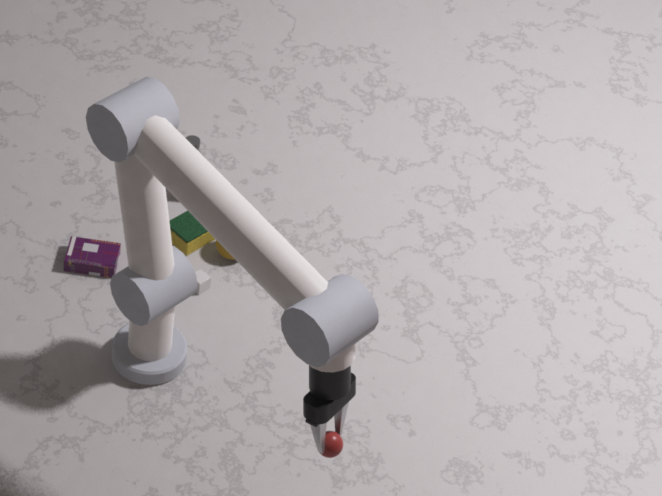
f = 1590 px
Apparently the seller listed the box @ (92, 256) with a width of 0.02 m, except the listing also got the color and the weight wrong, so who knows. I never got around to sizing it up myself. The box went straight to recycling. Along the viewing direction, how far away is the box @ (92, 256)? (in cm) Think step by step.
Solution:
Physical size ≈ 9.7 cm
Edges: (66, 253), (118, 260)
Apparent size = √((118 − 66)² + (260 − 253)²) = 52 px
Depth = focal length × physical size / apparent size = 1590 × 9.7 / 52 = 296.6 cm
